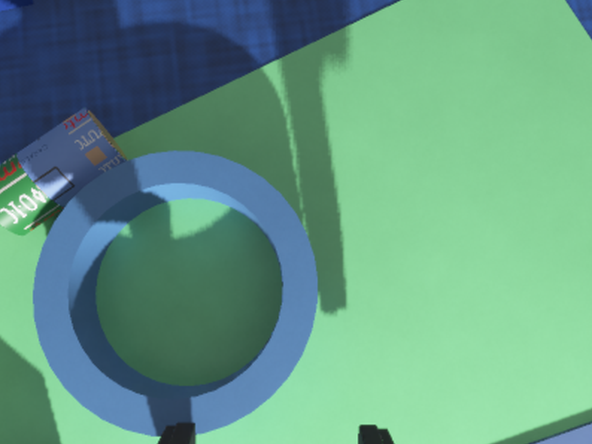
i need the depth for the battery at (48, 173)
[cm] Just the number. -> 15.9
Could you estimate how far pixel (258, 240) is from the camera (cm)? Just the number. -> 18.2
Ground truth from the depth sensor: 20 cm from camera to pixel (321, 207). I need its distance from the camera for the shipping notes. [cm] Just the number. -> 20
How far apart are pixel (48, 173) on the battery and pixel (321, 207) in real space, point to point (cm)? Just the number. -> 11.3
